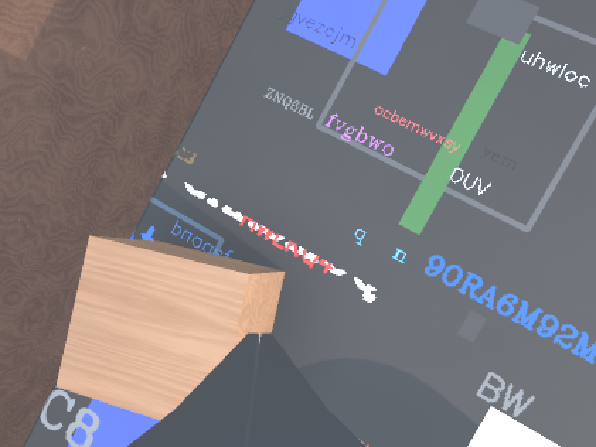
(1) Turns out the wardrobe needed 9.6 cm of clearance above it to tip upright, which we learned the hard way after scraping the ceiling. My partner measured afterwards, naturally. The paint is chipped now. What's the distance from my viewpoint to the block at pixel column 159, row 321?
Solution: Roughly 16 cm.
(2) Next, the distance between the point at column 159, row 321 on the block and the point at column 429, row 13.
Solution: Roughly 16.6 cm.
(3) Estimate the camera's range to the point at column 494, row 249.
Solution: Roughly 19 cm.
